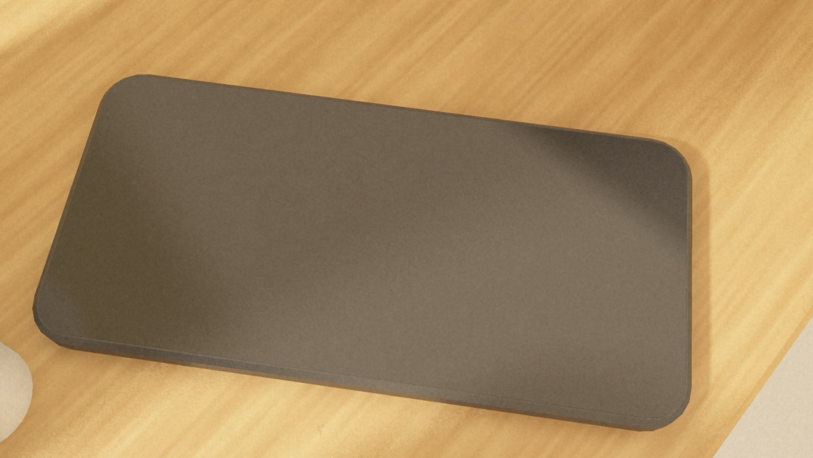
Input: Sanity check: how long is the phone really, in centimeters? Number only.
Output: 16
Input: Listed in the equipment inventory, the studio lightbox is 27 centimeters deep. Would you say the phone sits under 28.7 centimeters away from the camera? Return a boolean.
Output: true
